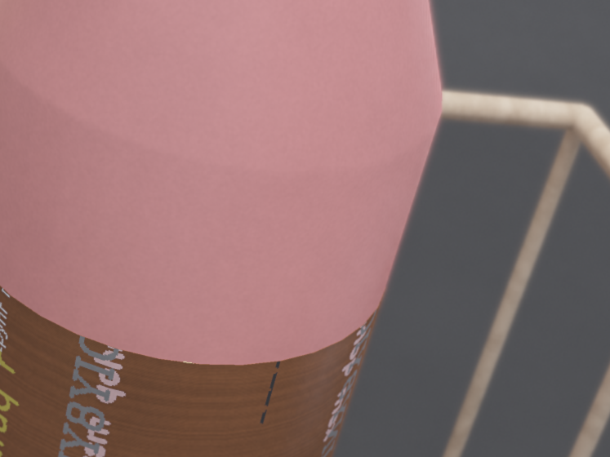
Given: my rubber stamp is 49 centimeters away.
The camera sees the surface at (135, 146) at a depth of 19 centimeters.
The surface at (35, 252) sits 21 centimeters from the camera.
